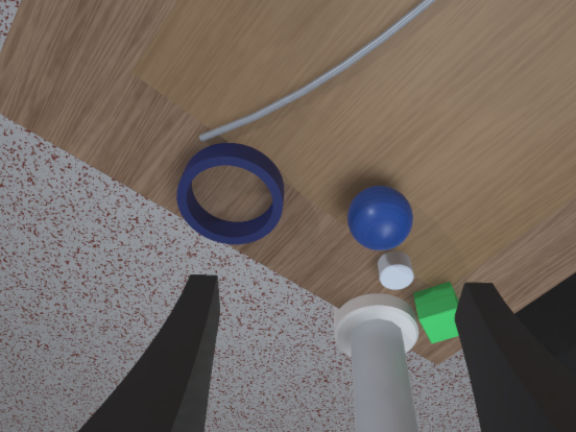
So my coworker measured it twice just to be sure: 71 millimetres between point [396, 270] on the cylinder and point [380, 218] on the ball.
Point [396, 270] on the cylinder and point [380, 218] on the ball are 71 millimetres apart.
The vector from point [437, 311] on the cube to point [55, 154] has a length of 1006 millimetres.
